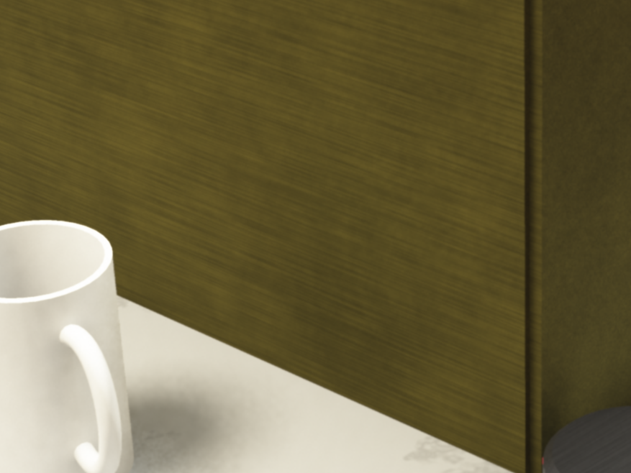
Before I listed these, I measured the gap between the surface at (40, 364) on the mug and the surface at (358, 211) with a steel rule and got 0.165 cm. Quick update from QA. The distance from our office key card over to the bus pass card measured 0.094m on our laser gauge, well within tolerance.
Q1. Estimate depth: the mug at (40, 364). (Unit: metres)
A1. ~0.942m.

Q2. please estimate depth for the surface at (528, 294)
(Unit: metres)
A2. ~0.937m.

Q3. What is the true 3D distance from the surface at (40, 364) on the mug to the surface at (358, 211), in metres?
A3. 0.165 cm can't be right. It looks like about 0.165m.

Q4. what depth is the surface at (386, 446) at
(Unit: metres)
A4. ~1.01m.

